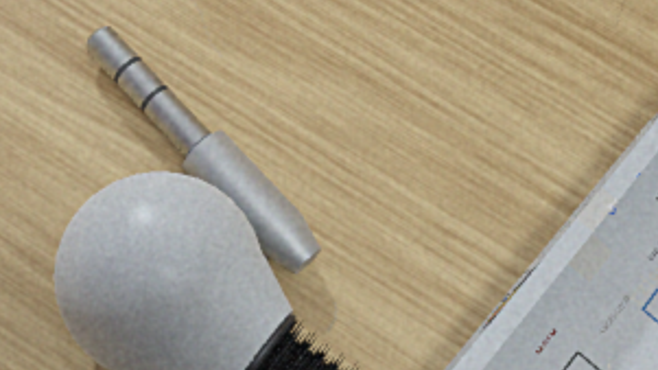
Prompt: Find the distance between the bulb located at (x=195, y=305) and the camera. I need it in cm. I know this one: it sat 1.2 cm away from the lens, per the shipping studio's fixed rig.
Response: That 1.2 cm doesn't fit this picture. I'd estimate 16.3 cm.

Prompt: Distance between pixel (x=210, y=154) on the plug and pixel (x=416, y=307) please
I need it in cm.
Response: 4.6 cm

